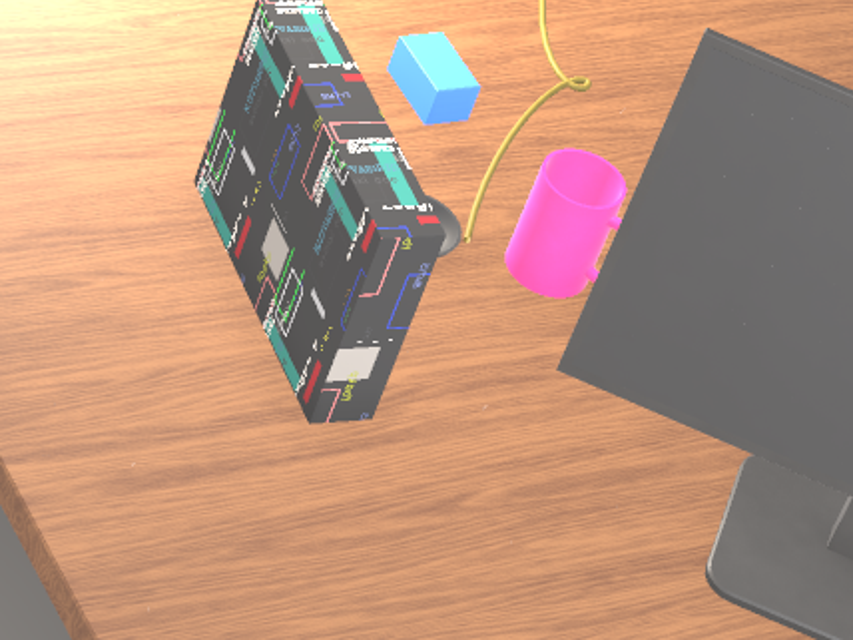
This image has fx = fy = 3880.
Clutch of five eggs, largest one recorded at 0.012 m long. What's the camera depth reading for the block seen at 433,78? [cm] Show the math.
Actual size ≈ 8.3 cm
Edges: (406, 37), (461, 120)
Apparent size = √((461 − 406)² + (120 − 37)²) = 100 px
Distance from the camera = focal length × actual size ÷ apparent size = 3880 × 8.3 ÷ 100 = 322.0 cm
